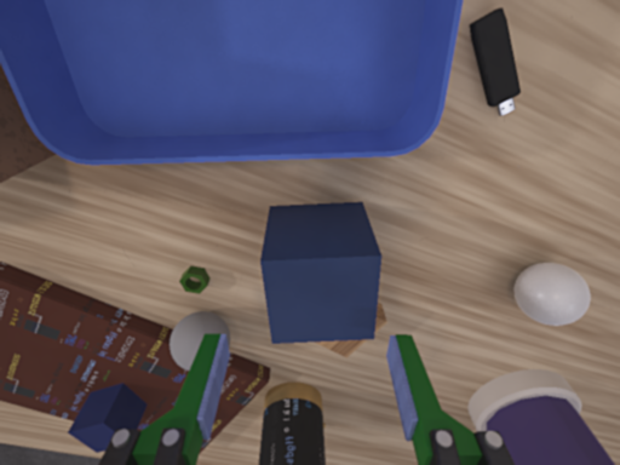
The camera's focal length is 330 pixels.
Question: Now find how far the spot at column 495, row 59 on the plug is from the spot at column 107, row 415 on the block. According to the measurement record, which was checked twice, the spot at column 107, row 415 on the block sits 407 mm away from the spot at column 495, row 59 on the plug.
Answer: 407 mm

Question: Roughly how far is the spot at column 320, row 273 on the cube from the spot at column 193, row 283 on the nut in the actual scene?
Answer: 136 mm

